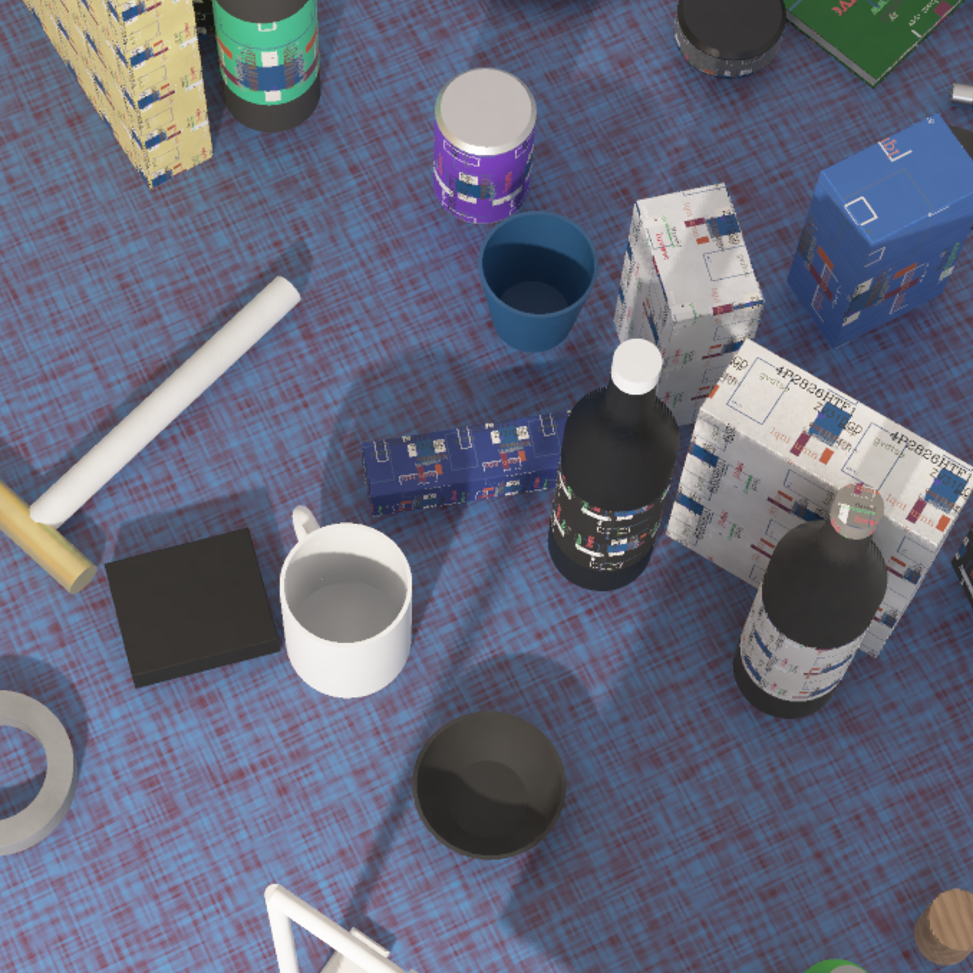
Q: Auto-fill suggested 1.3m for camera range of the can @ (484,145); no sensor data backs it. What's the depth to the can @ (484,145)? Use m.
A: 1.8
